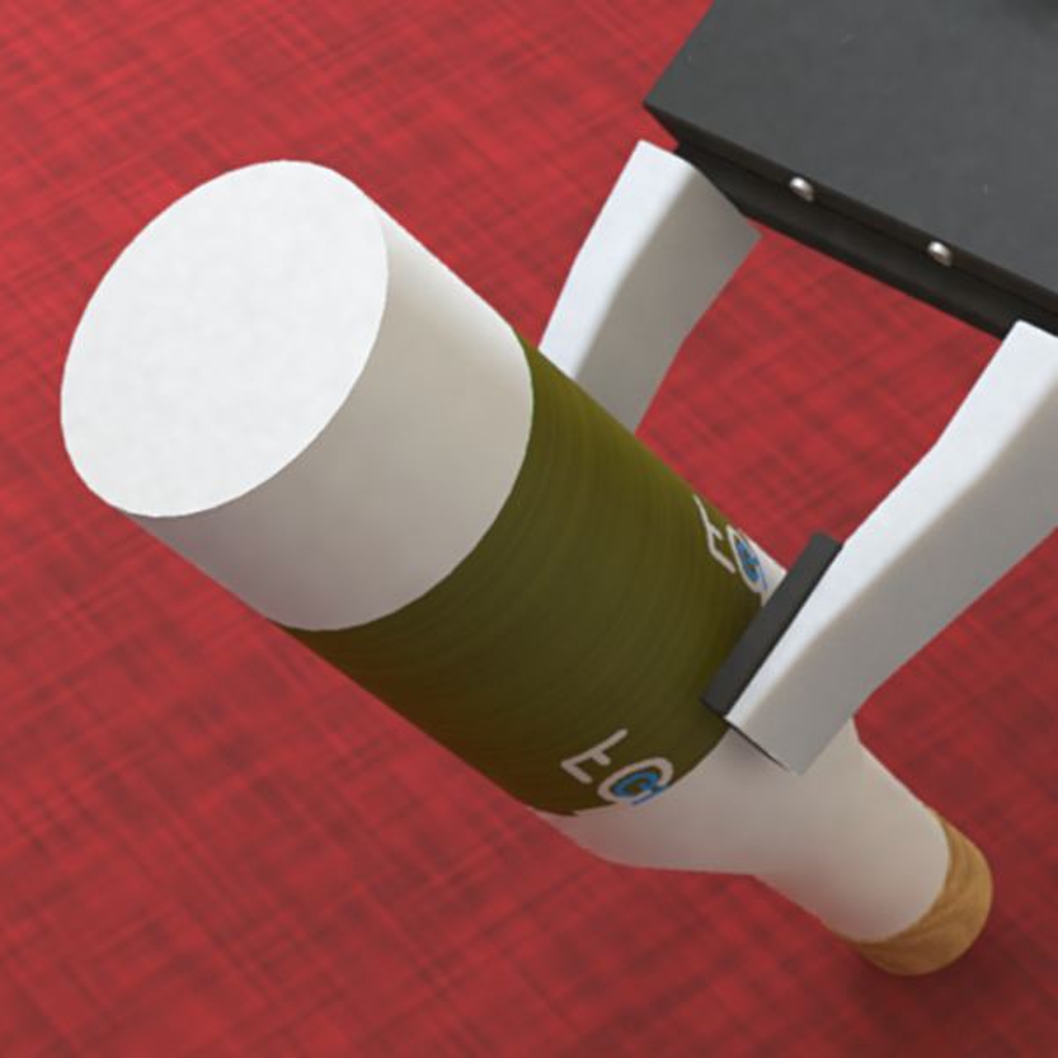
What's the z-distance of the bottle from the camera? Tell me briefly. Roughly 22.1 inches from the viewpoint.
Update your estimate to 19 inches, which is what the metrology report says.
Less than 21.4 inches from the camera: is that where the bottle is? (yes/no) Yes.
